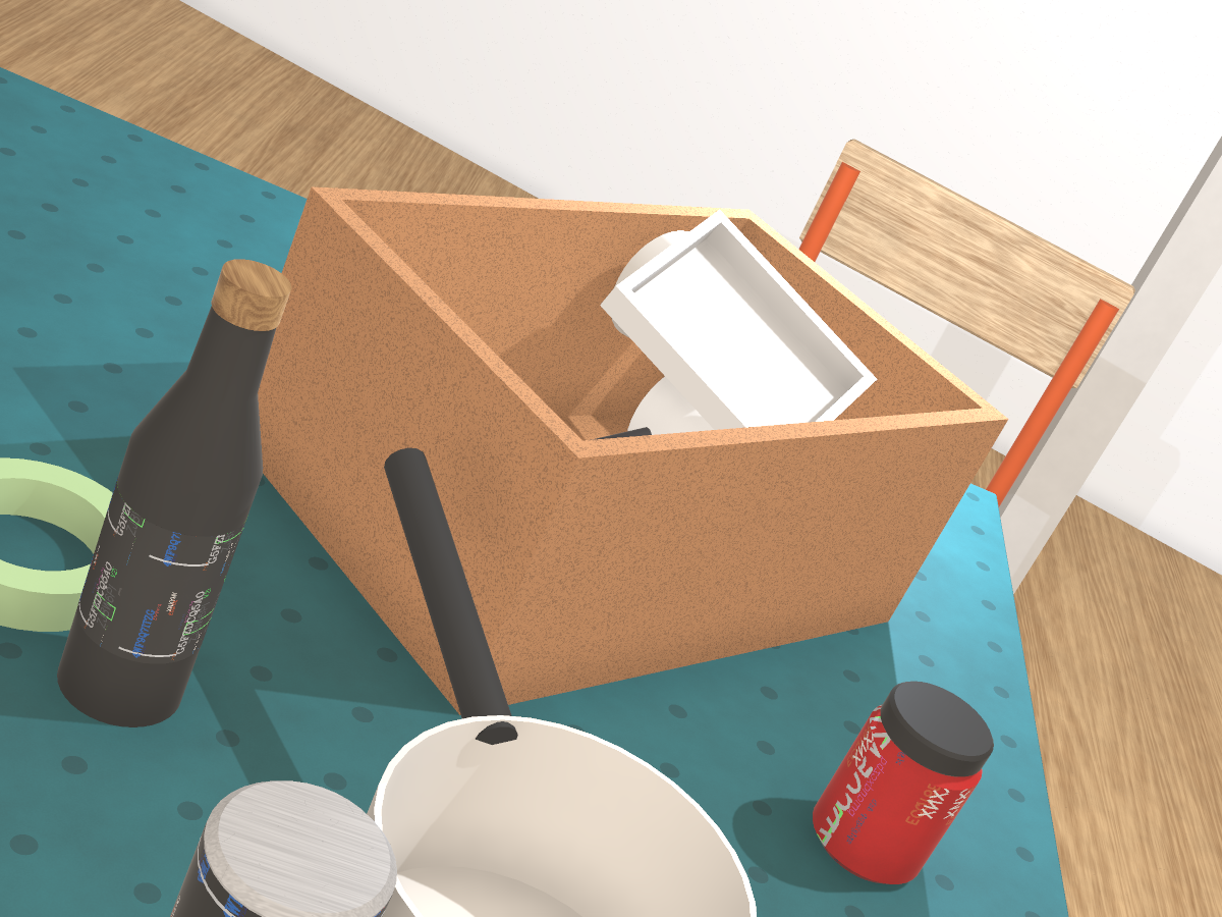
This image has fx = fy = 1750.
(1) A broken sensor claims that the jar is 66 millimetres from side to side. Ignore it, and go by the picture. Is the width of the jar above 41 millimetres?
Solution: yes
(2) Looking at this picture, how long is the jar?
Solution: 110 millimetres
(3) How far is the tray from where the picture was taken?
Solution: 1115 millimetres
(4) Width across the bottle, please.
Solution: 58 millimetres
